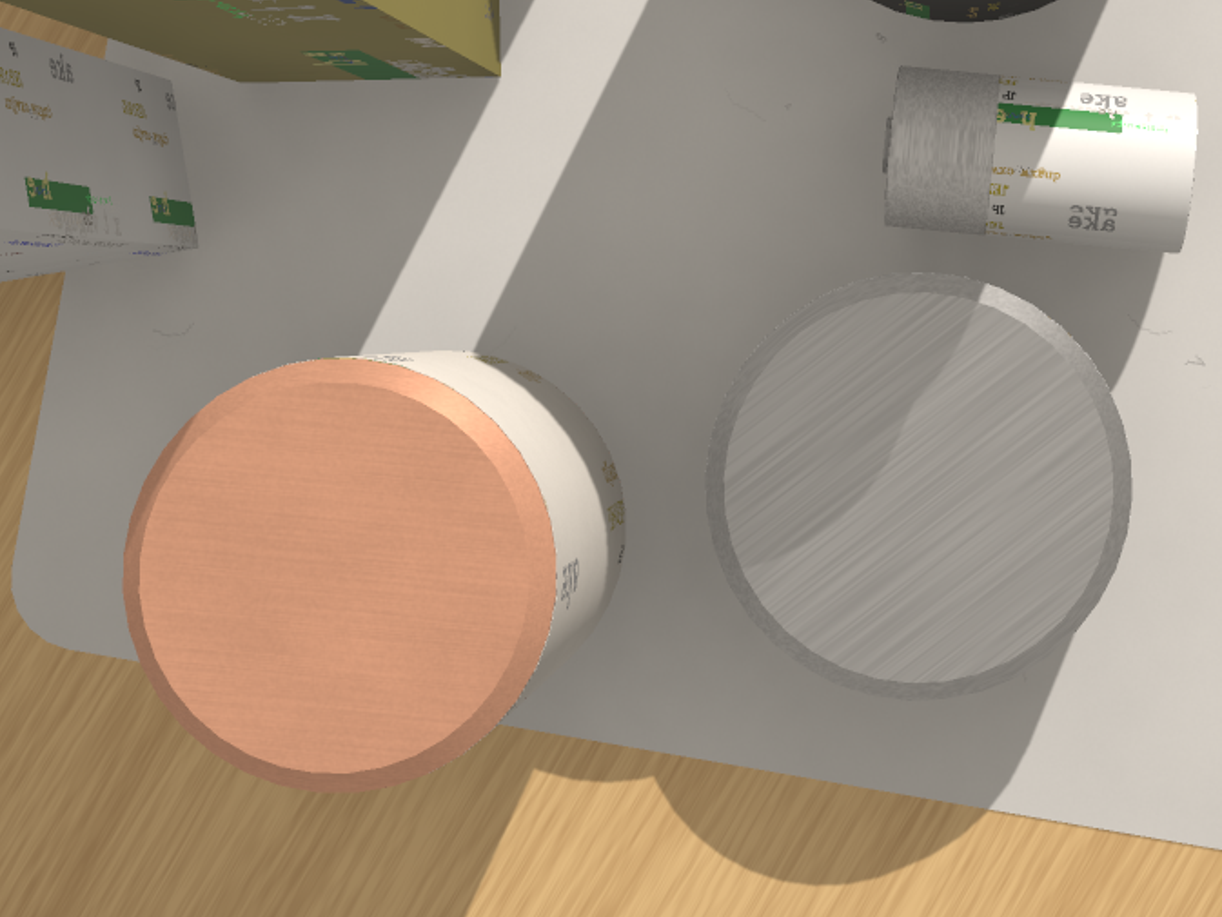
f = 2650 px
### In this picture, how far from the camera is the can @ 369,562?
~17.6 inches

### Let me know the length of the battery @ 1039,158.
~2.4 inches

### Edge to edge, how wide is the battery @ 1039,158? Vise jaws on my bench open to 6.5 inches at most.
~1.3 inches

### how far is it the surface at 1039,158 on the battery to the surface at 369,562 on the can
~6.2 inches

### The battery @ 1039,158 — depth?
~20.8 inches

